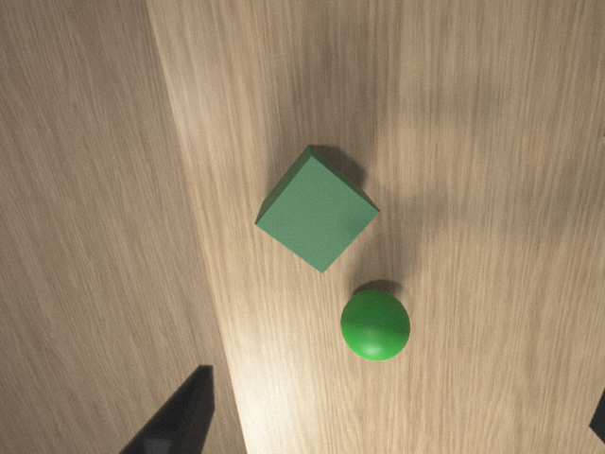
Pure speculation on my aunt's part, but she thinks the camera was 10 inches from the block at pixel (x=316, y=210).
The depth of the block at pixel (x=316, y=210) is 8.7 inches.
